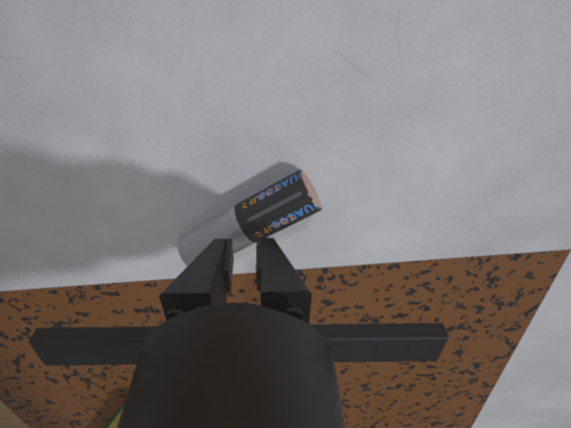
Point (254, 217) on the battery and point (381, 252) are 82 millimeters apart.
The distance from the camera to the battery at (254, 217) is 154 millimeters.
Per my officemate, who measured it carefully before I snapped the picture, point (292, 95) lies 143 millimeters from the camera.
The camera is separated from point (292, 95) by 143 millimeters.
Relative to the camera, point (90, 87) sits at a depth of 135 millimeters.
